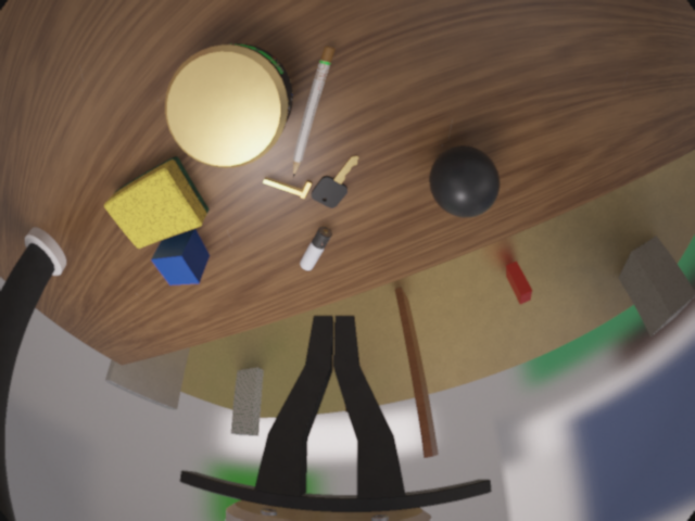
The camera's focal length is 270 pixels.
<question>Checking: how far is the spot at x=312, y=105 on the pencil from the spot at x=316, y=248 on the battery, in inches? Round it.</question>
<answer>about 5 inches</answer>
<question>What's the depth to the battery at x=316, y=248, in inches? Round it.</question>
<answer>about 10 inches</answer>
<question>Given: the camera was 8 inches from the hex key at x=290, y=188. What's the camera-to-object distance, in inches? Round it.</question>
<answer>8 inches</answer>
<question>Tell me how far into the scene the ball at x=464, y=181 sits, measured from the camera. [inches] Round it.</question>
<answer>about 6 inches</answer>
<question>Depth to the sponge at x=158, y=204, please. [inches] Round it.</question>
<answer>about 7 inches</answer>
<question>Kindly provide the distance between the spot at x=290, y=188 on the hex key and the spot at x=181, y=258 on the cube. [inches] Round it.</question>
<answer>about 5 inches</answer>
